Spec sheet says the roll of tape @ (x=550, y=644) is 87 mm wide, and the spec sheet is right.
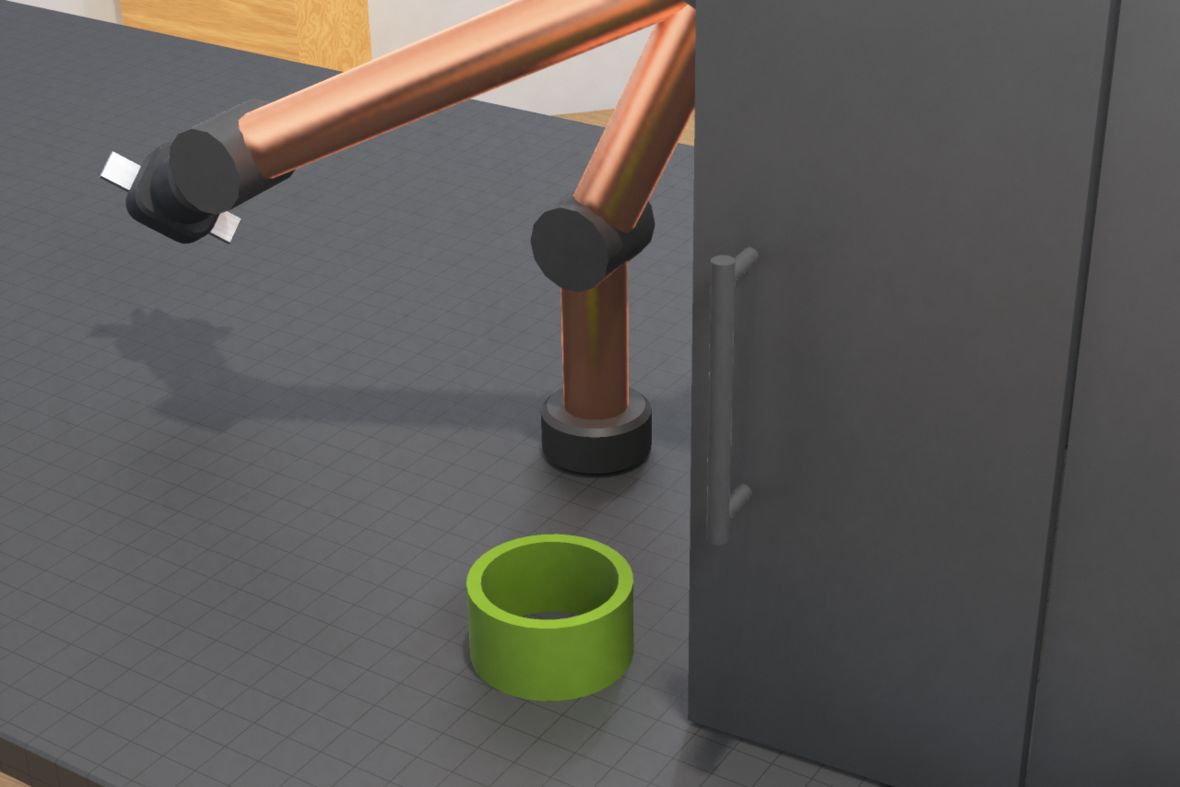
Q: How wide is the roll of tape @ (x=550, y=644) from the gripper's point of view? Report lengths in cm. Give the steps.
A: Physical size = 8.7 cm (from the question)
Answer: 8.7 cm
